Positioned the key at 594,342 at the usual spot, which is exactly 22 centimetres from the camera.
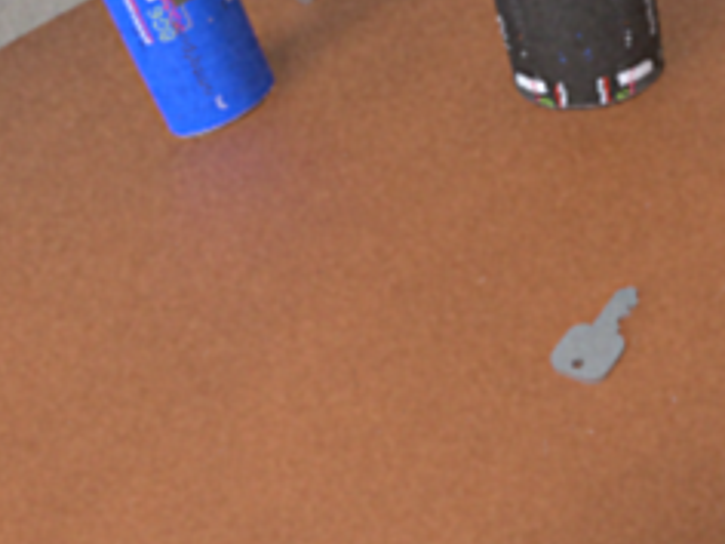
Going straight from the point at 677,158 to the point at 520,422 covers 14 centimetres.
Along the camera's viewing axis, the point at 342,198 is 34.1 centimetres out.
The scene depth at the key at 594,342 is 22 centimetres.
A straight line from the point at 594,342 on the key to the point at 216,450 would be 13.2 centimetres long.
